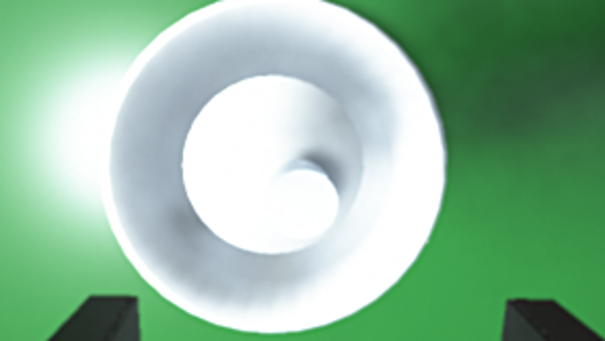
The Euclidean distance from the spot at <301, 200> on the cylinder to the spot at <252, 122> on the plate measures 4.5 cm.
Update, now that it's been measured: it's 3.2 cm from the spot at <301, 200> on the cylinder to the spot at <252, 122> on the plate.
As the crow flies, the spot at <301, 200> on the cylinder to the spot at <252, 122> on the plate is 3.2 cm.
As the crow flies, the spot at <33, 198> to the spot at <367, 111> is 11.7 cm.
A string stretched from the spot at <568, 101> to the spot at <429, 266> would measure 7.4 cm.
